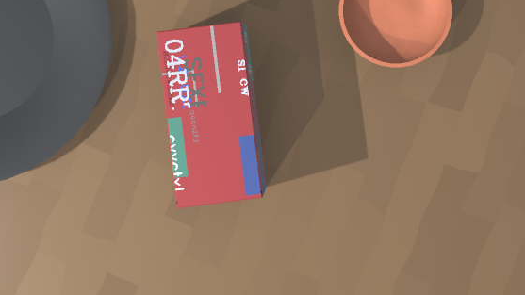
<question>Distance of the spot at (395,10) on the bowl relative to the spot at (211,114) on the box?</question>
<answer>16.9 centimeters</answer>
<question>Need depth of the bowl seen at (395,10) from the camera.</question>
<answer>82.8 centimeters</answer>
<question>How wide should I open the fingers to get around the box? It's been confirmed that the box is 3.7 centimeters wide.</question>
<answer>3.7 centimeters</answer>
